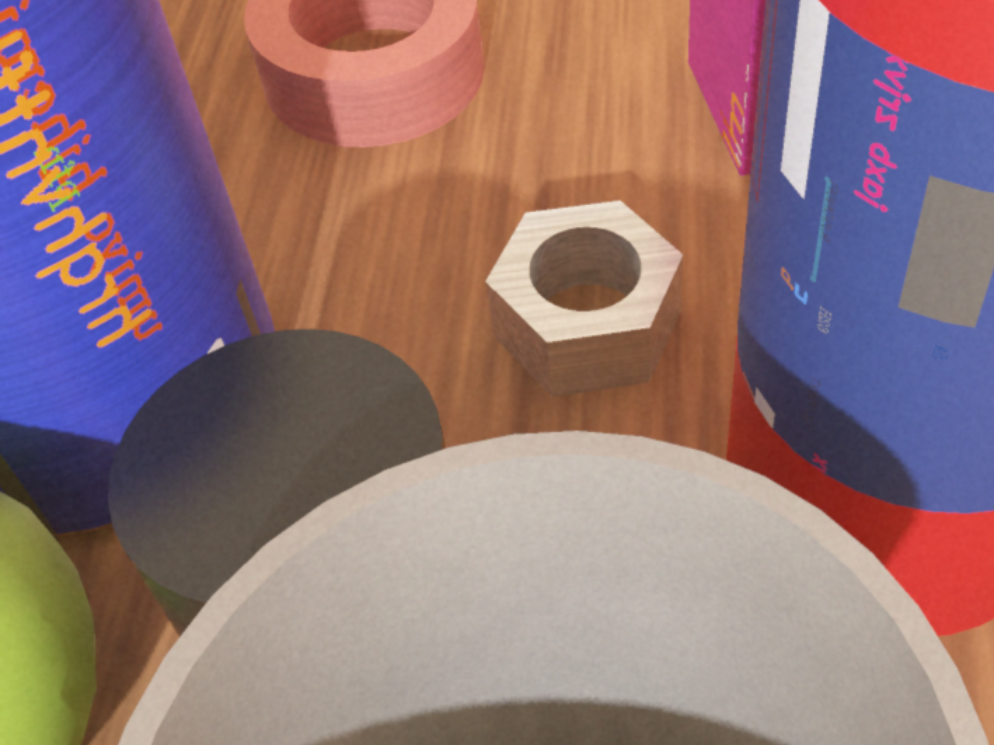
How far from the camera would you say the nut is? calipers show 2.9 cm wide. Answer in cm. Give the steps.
Physical span ≈ 2.9 cm (from the question)
Endpoints: (490, 310), (680, 286)
Apparent span = √((680 - 490)² + (310 - 286)²) = 192 px
Focal length ≈ 1270 px
Distance from the camera = focal length × physical span / apparent span = 1270 × 2.9 / 192 = 19.2 cm
